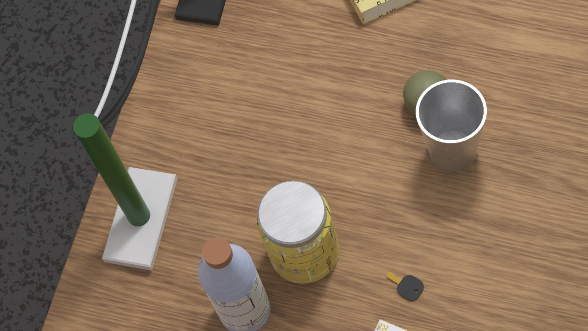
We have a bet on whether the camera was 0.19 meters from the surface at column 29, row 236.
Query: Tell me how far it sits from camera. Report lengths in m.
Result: 2.72
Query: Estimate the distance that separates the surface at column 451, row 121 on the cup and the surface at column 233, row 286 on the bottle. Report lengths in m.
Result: 0.35
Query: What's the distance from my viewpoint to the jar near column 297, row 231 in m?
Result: 1.53
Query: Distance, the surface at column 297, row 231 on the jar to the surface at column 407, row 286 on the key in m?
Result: 0.17
